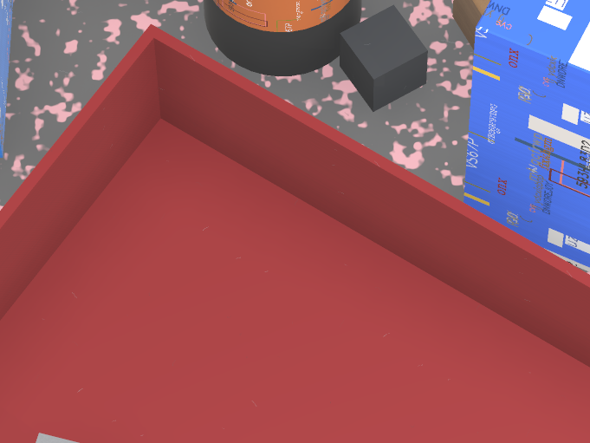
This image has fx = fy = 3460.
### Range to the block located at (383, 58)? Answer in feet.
5.3 ft

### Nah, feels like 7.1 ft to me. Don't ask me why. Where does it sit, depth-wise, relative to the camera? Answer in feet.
5.3 ft

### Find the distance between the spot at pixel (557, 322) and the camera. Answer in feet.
5.1 ft

